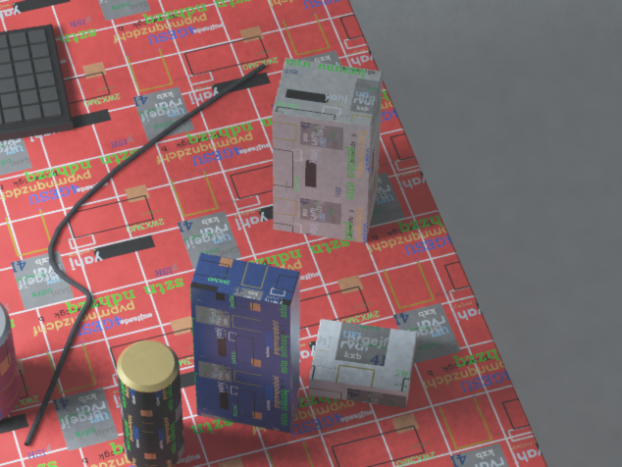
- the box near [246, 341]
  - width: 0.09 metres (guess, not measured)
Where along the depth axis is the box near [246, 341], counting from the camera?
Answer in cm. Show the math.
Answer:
Actual span ≈ 9.3 cm
Edge pixels: (193, 343), (299, 343)
Apparent span = 299 - 193 = 106 px
Focal length ≈ 2600 px
Distance from the camera = focal length × actual span / apparent span = 2600 × 9.3 / 106 = 228.1 cm
